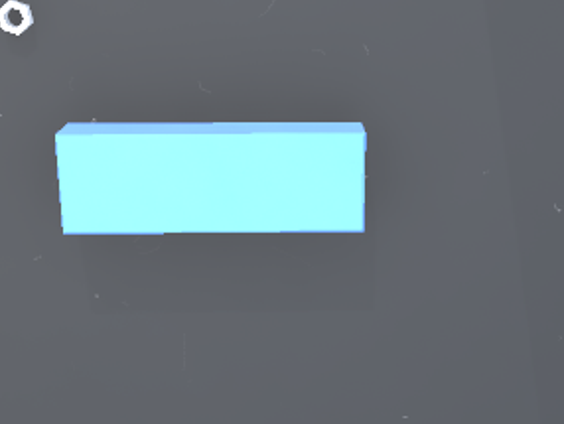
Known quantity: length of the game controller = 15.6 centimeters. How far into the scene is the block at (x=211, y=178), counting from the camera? 33 centimeters
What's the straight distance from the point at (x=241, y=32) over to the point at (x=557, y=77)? 11 centimeters
